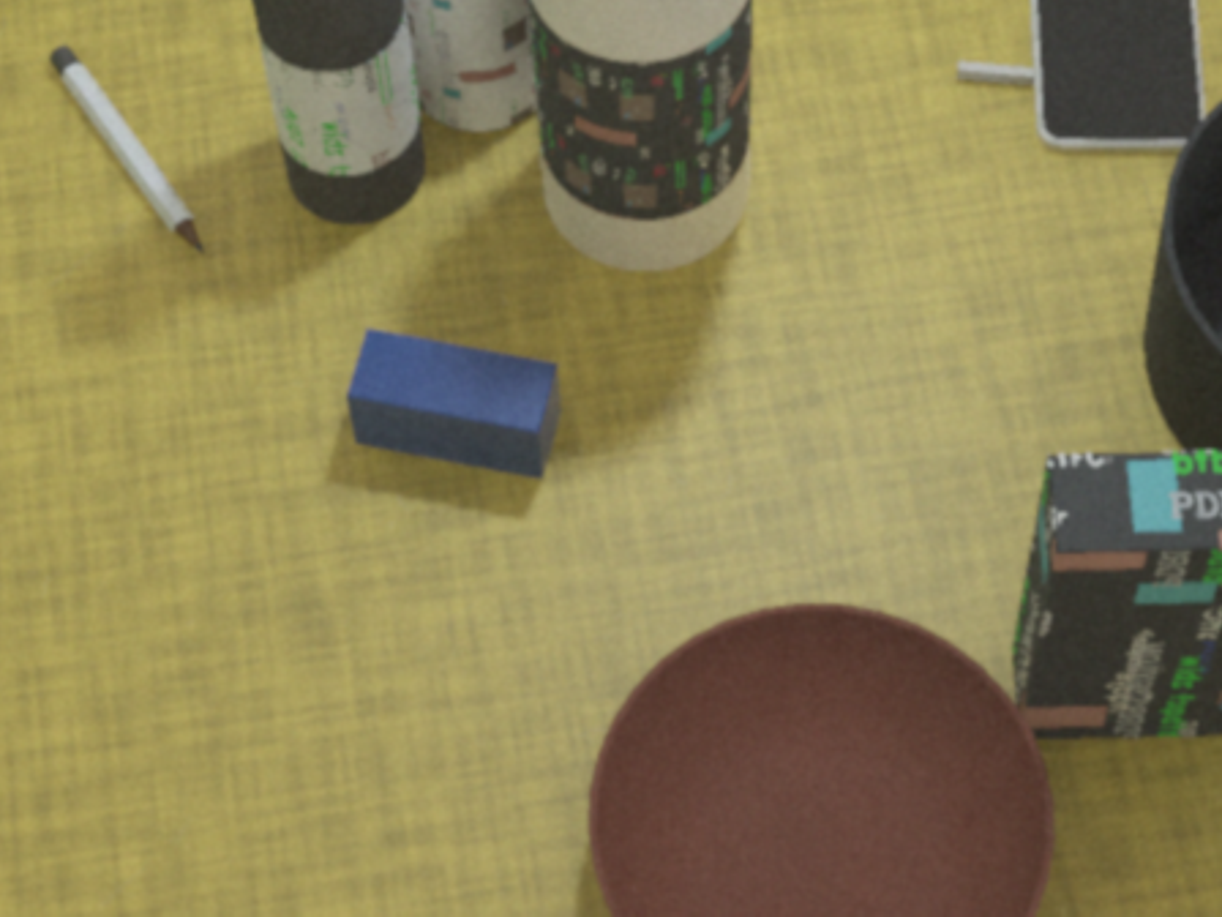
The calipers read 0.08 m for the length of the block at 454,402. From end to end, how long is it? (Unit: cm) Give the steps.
Physical size = 8.0 cm, as given
Answer: 8.0 cm
